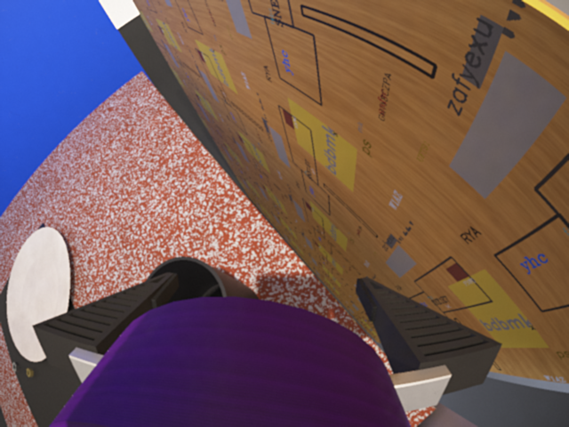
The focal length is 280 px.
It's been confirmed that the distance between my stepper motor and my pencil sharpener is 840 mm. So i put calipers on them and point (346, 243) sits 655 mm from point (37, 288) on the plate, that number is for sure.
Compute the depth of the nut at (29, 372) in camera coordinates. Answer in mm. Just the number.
336
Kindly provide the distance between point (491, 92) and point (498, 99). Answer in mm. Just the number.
4
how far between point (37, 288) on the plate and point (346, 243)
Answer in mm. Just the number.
655
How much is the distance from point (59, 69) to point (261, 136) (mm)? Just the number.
745
